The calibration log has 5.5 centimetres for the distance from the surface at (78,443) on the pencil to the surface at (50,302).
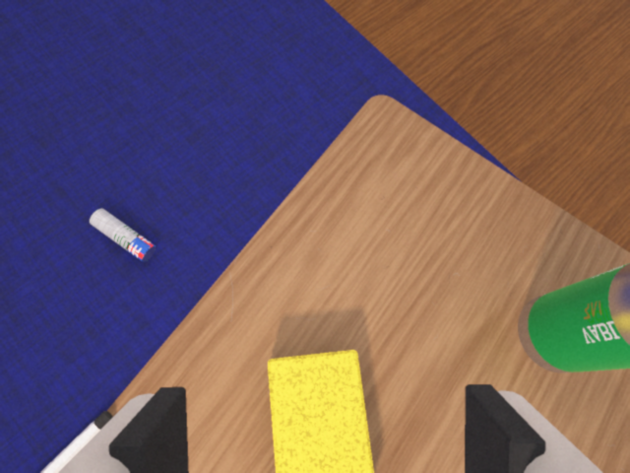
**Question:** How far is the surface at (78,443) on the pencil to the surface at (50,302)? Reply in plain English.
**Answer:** The answer is 5.5 centimetres.

